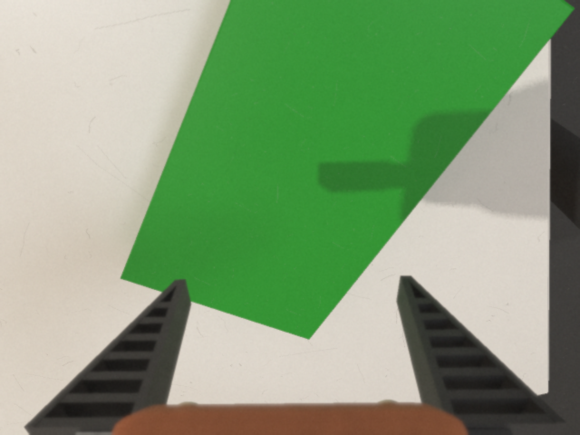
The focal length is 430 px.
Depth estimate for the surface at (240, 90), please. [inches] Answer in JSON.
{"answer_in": 6.7}
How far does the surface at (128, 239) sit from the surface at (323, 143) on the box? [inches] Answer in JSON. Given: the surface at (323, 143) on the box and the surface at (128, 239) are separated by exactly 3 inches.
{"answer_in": 3}
